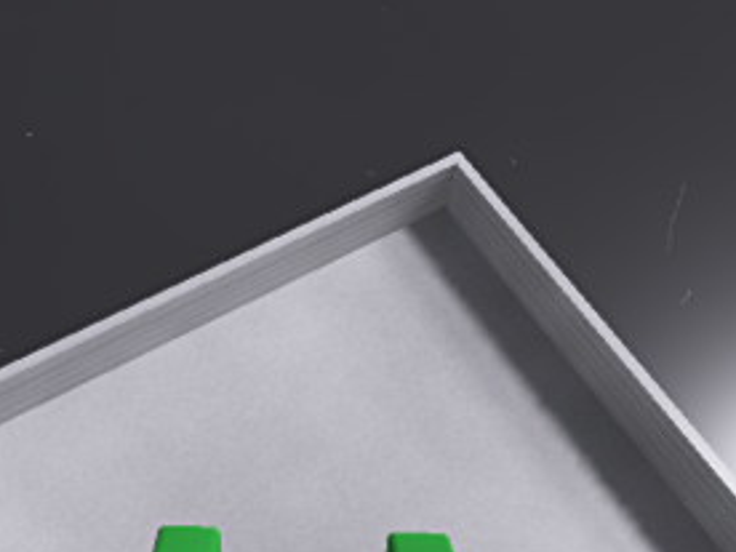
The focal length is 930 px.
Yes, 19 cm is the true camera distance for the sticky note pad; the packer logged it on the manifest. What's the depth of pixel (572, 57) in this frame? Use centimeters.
Close to 23.1 cm.
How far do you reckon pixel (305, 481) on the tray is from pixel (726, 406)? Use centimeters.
Looks like 8.2 cm.
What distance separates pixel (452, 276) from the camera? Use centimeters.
About 19.2 cm from the camera.
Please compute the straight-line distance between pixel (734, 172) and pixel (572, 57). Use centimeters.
Straight line: 4.6 cm.
